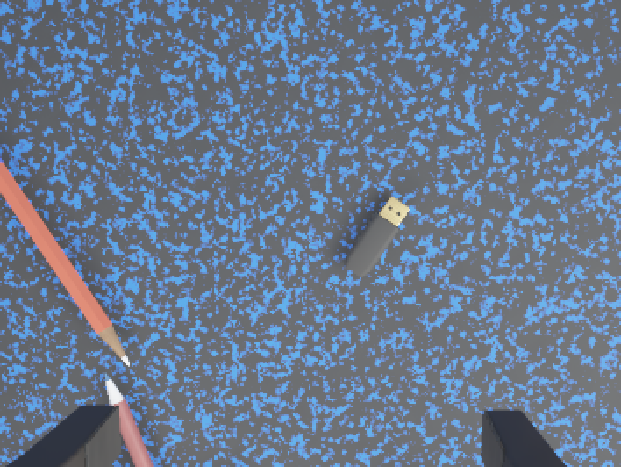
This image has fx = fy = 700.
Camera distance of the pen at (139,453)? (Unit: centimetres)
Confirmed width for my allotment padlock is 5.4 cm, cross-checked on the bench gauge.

40.5 cm

